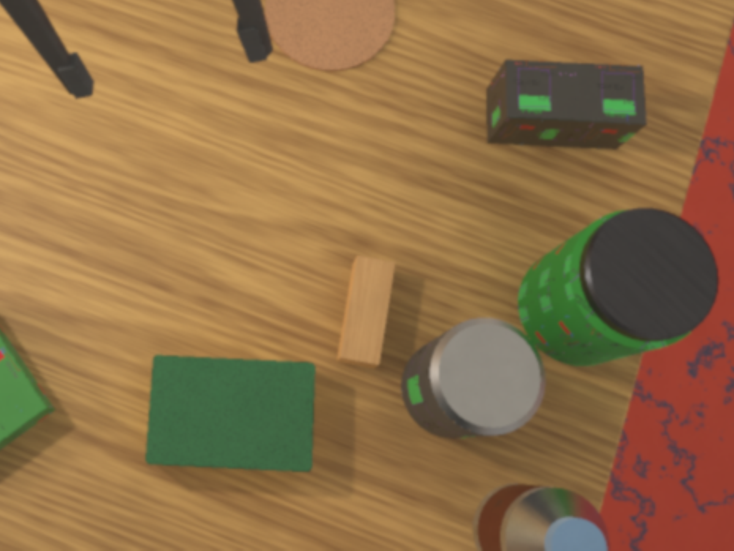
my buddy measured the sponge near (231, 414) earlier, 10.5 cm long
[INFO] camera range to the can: 57.2 cm.
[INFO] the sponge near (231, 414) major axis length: 10.5 cm.
